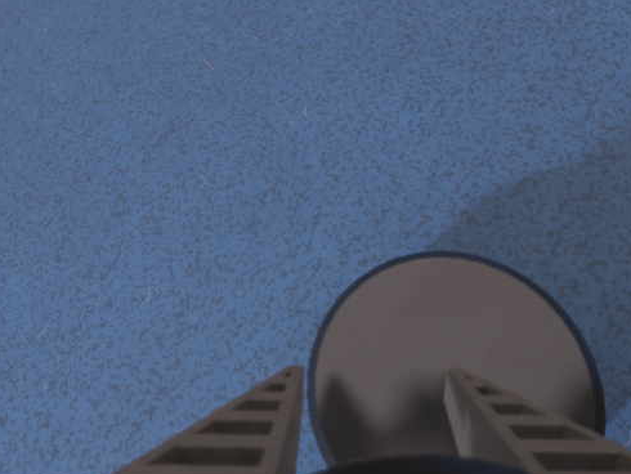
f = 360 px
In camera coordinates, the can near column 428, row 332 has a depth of 10.8 cm.
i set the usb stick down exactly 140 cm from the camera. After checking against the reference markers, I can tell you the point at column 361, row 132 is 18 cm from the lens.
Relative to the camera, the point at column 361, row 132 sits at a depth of 18 cm.
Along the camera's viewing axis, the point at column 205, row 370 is 15.1 cm out.
